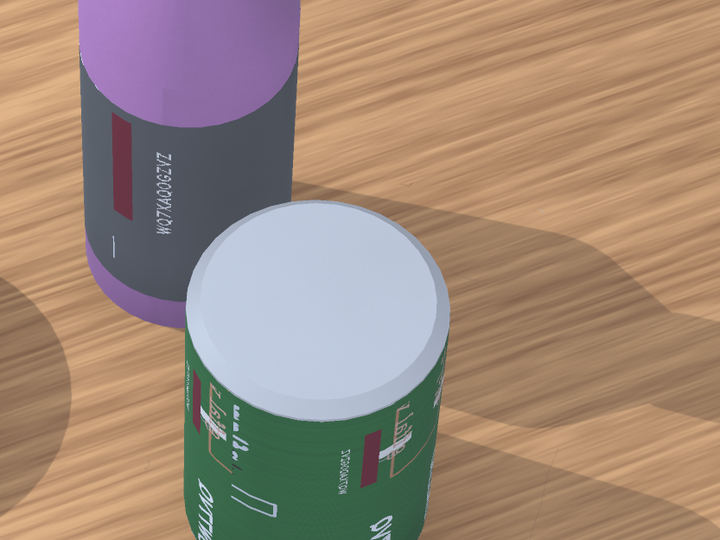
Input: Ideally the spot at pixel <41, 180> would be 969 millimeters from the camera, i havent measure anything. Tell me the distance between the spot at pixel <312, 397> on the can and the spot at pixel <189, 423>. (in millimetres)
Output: approximately 64 millimeters
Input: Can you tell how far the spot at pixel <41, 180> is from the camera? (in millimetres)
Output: approximately 1147 millimeters
